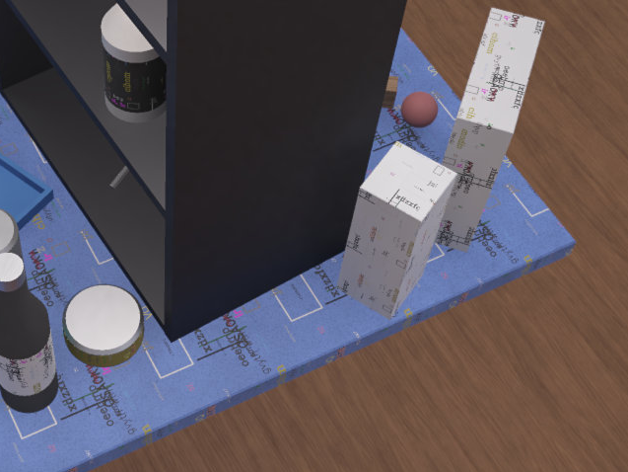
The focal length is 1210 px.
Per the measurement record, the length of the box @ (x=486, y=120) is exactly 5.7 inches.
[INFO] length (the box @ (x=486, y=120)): 5.7 inches
